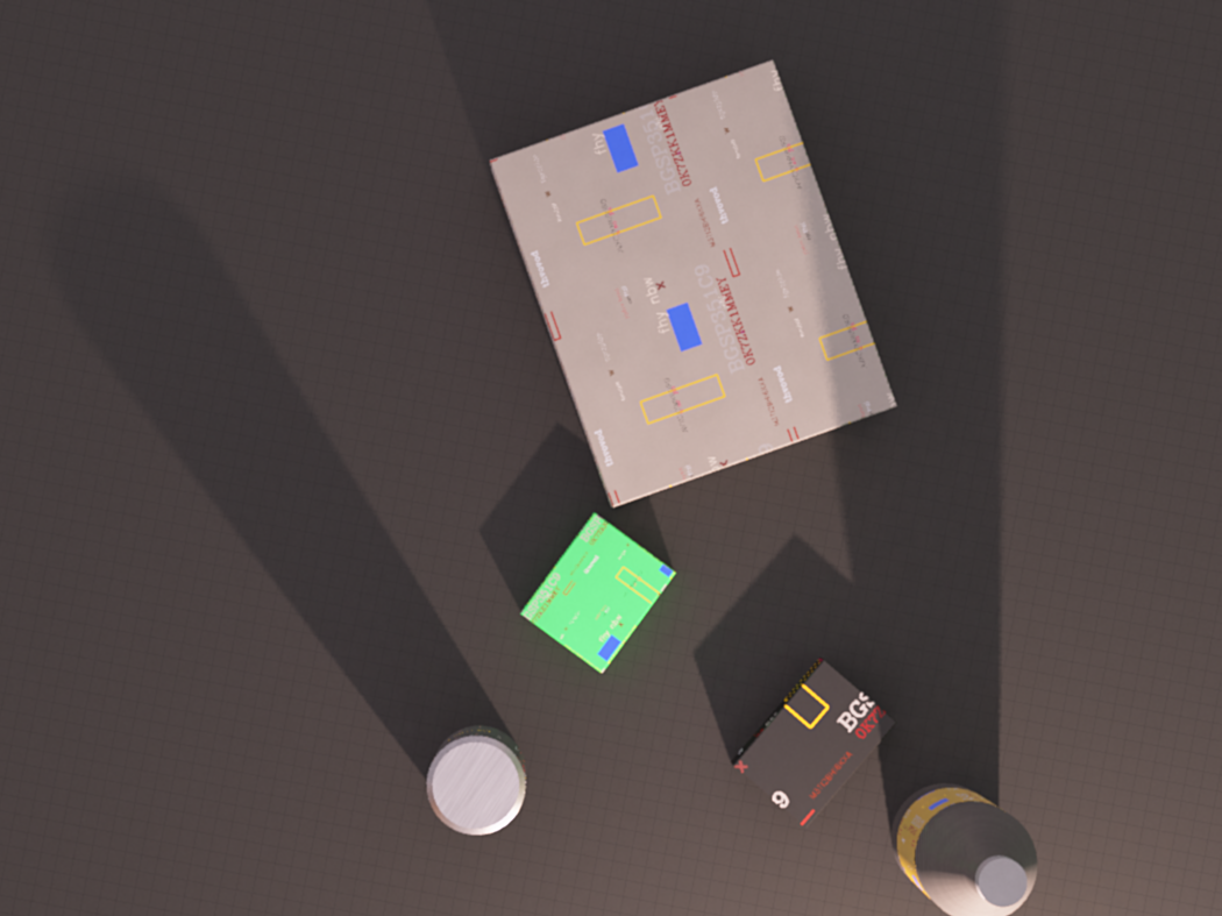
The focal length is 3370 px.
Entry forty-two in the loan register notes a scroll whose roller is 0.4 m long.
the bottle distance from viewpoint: 2.1 m
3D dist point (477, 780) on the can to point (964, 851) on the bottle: 0.3 m
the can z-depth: 2.3 m
